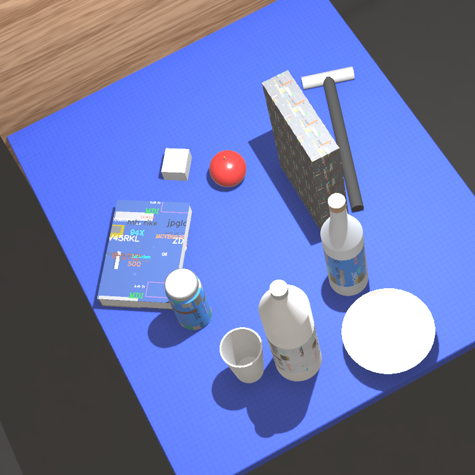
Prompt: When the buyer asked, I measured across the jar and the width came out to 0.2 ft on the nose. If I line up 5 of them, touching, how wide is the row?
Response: 1 ft

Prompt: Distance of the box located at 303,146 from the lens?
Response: 6.4 ft

